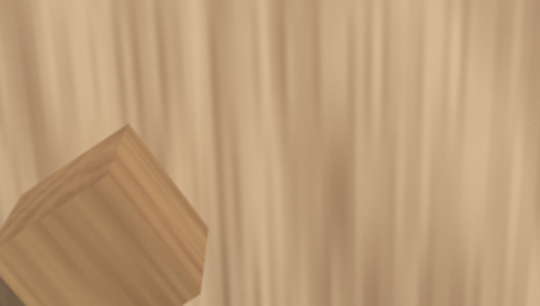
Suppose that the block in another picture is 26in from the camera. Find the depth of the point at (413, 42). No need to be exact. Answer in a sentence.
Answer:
The distance from the camera to the point at (413, 42) is 8in.
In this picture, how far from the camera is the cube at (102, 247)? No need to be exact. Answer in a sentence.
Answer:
Relative to the camera, the cube at (102, 247) sits at a depth of 7in.
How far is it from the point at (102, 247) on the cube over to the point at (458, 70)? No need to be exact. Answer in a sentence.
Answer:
In the real scene, the point at (102, 247) on the cube and the point at (458, 70) are separated by 3in, point to point.
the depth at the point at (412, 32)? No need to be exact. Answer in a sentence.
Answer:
The camera depth at the point at (412, 32) is 8in.
